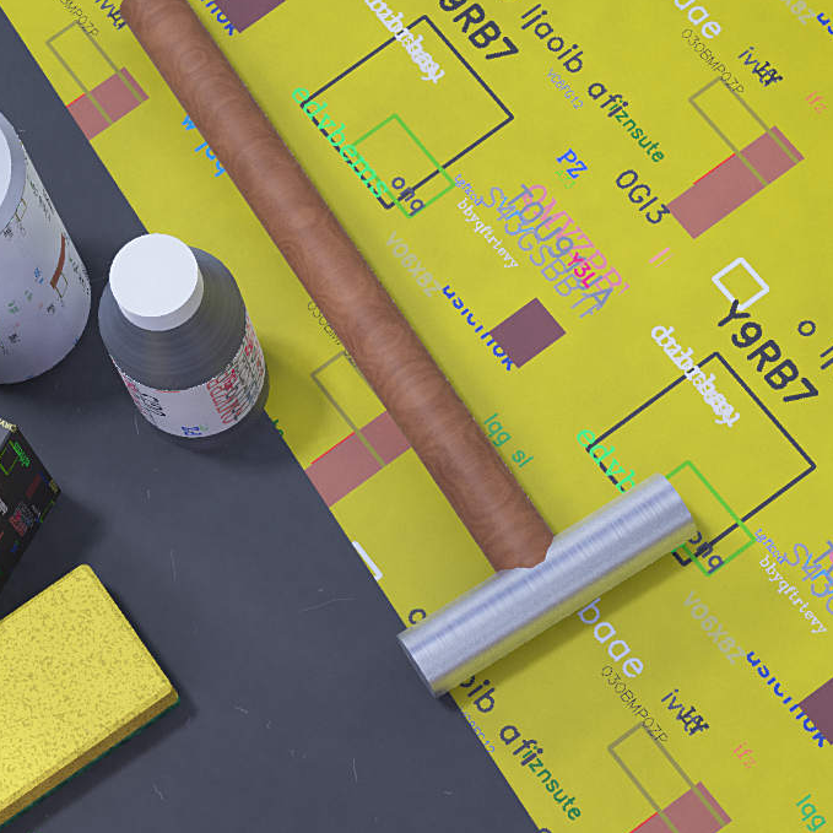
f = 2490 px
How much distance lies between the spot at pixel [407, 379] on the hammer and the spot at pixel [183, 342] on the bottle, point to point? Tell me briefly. Around 96 millimeters, point to point.
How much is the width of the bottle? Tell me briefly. 49 millimeters
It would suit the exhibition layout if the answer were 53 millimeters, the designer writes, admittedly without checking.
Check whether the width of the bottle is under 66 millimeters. yes
